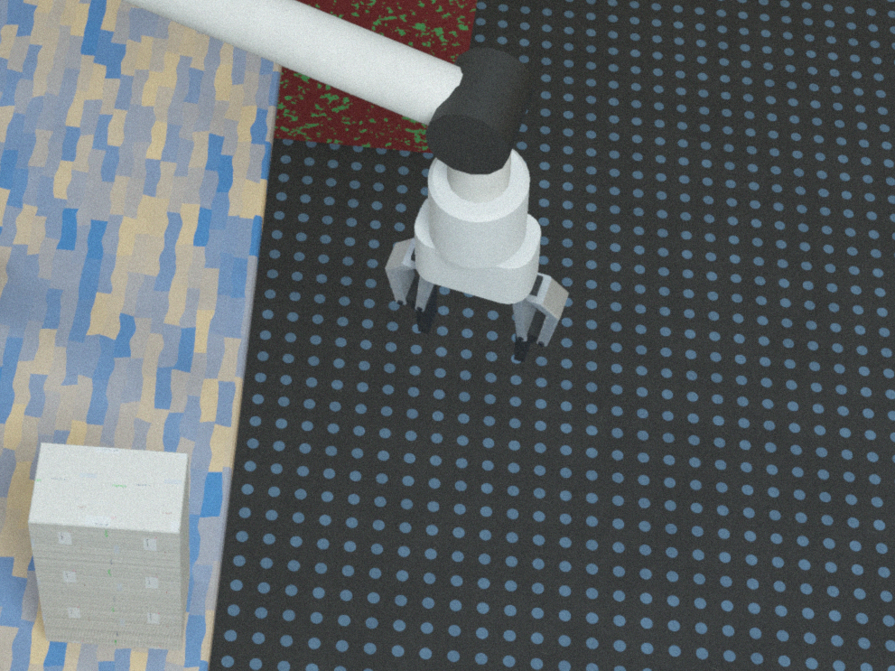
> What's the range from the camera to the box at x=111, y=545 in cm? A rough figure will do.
127 cm.
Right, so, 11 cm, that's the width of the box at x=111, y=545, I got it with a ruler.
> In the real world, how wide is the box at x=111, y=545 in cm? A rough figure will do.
11 cm.
